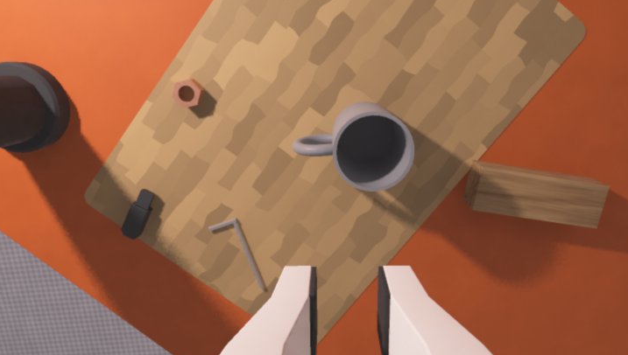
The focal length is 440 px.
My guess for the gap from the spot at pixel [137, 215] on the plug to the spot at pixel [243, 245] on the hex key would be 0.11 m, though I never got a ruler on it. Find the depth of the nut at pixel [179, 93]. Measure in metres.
roughly 0.44 m

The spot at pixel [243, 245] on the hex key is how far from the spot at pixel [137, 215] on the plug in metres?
roughly 0.115 m

